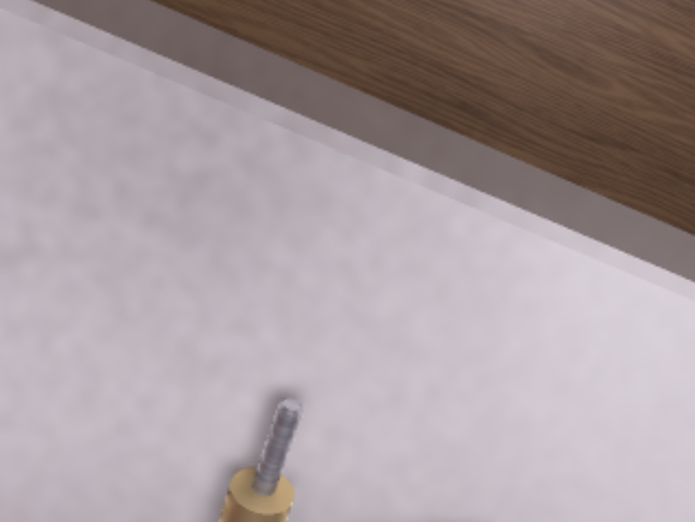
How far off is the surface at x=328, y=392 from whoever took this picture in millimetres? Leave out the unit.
124
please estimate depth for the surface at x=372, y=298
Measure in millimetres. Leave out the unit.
117
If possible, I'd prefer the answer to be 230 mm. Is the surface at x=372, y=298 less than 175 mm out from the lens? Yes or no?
yes
